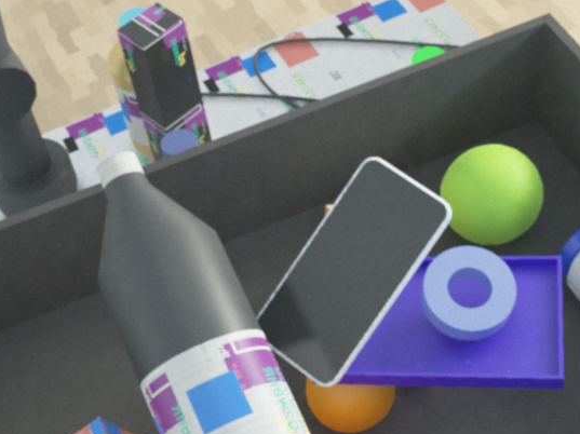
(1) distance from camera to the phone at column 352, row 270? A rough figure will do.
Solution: 31 inches.
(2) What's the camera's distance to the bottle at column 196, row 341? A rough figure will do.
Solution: 27 inches.
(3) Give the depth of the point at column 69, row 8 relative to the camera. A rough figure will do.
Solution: 96 inches.
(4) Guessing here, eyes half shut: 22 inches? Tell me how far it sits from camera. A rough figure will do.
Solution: 96 inches.
